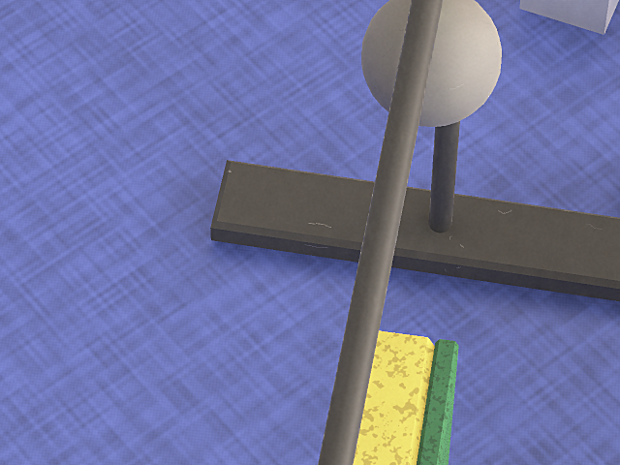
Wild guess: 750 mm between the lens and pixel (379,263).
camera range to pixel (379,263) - 680 mm
